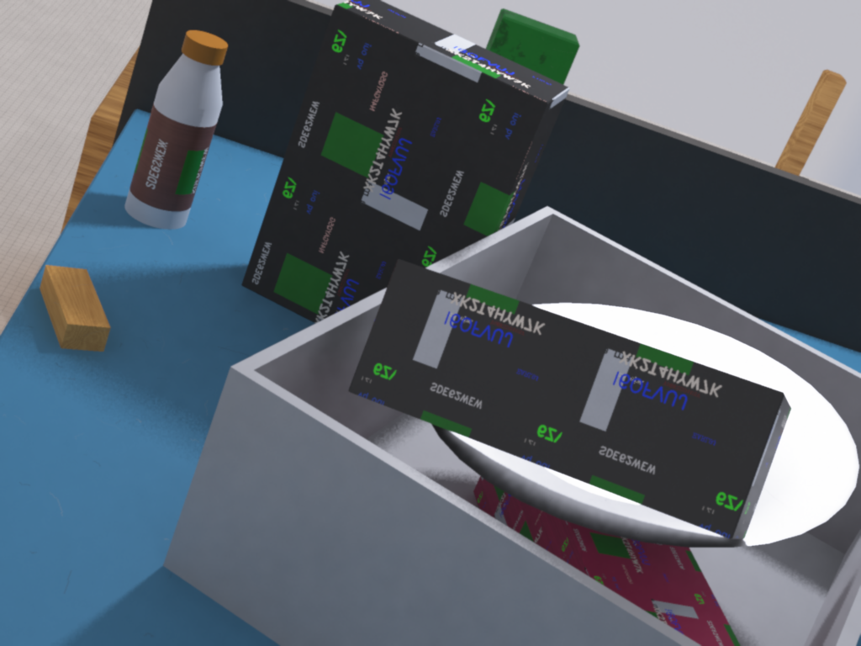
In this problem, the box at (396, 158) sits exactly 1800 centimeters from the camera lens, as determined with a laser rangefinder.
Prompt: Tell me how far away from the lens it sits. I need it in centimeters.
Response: It looks closer to 91.1 centimeters, so I'd double-check that 1800 centimeters.

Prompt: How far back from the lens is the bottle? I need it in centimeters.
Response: 98.1 centimeters

